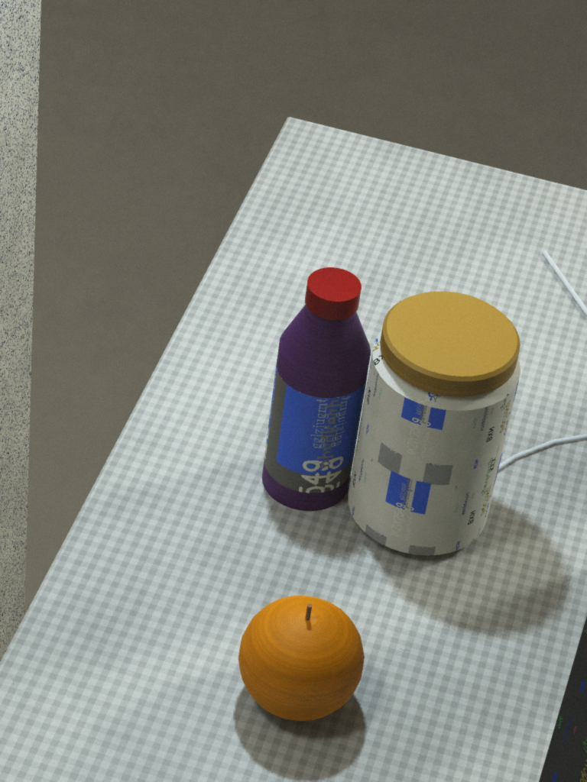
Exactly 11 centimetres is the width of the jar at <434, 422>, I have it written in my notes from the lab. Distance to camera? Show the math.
True size ≈ 11.0 cm (from the question)
Opposite edges: (362, 409), (505, 437)
Apparent size = √((505 − 362)² + (437 − 409)²) = 146 px
Focal length ≈ 2100 px
Depth = focal length × true size ÷ apparent size = 2100 × 11.0 ÷ 146 = 158.2 cm
